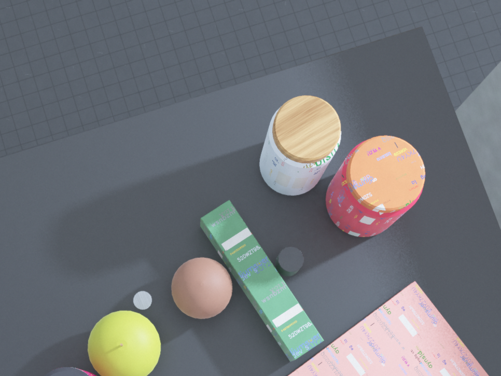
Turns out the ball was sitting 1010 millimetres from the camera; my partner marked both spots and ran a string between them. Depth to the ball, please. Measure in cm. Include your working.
Distance ≈ 101.0 cm (as stated)
There's nothing to calculate: the depth is 101.0 cm.
